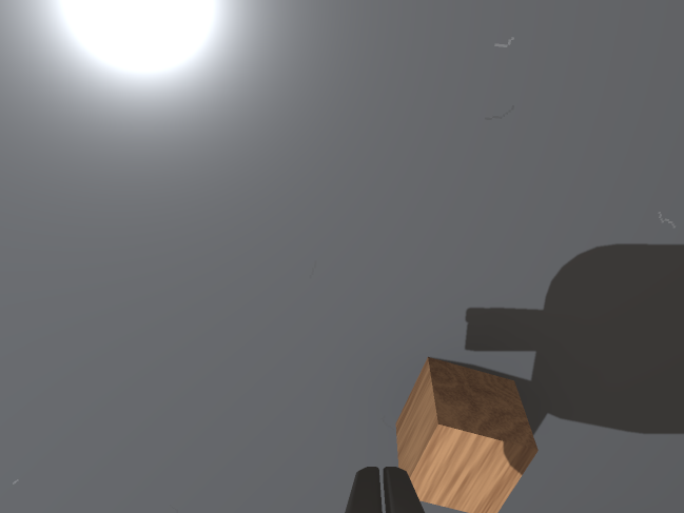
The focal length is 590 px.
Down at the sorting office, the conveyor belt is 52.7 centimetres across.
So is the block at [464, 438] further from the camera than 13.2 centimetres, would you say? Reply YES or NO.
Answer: YES.
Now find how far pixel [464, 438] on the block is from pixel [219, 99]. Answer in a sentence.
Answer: The segment joining pixel [464, 438] on the block and pixel [219, 99] has a length of 13.4 centimetres.
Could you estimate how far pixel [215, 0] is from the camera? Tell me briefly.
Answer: Pixel [215, 0] has a depth from the camera of 16.8 centimetres.
